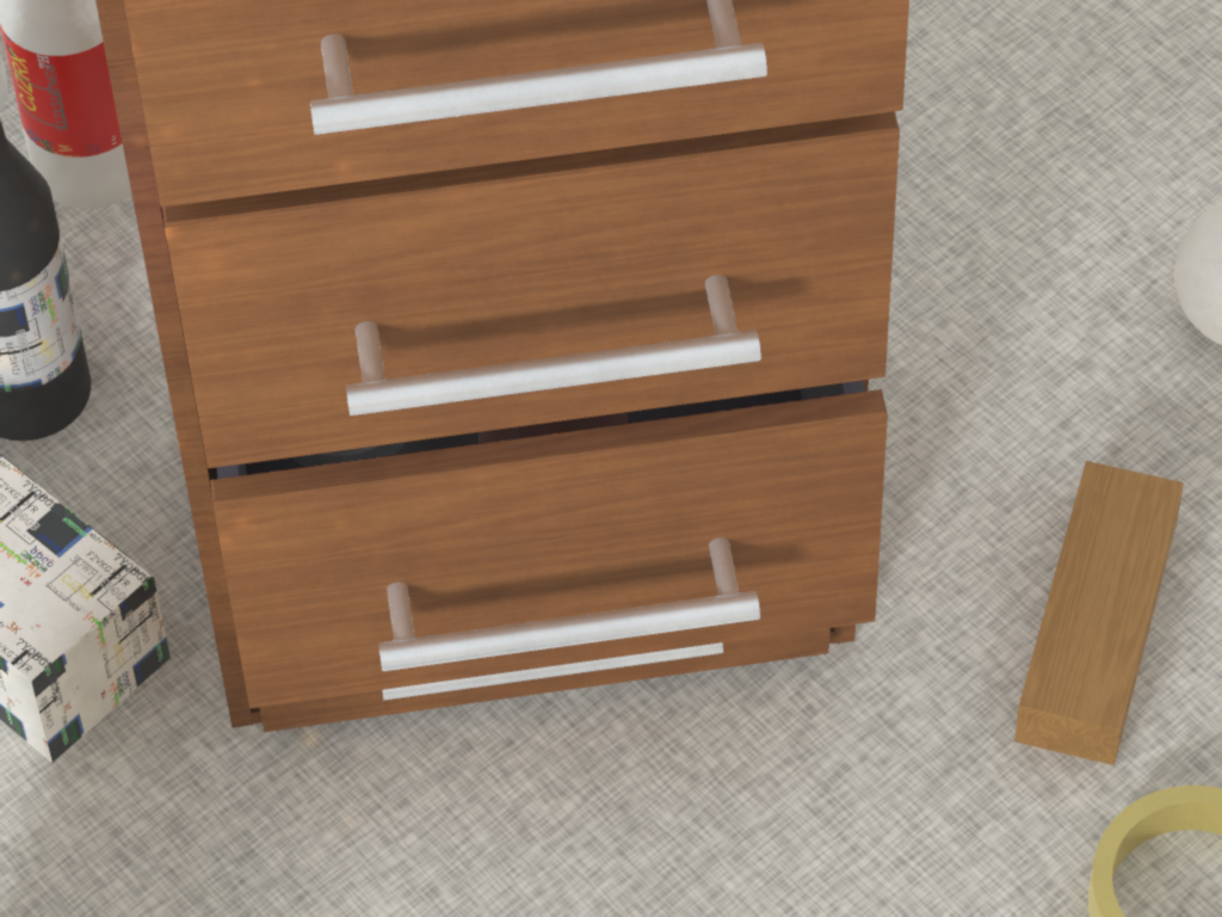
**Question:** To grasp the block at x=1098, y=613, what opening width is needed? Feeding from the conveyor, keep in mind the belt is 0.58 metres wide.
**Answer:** 0.05 metres

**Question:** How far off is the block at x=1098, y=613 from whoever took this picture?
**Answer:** 1.82 metres

